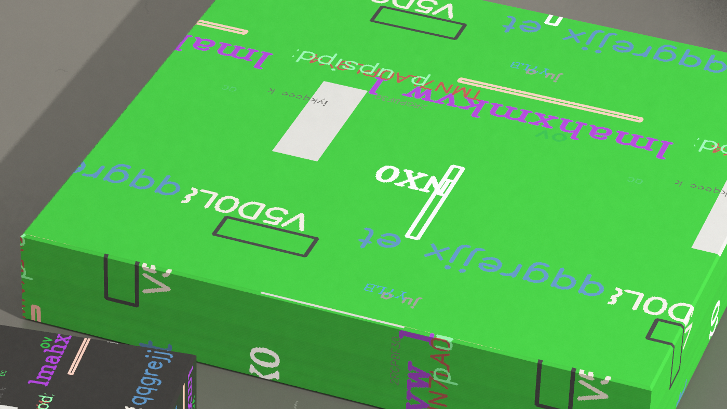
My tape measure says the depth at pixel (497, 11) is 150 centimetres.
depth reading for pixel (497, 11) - 150 centimetres
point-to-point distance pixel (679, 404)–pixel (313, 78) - 22.7 centimetres
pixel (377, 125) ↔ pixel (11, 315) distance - 17.4 centimetres
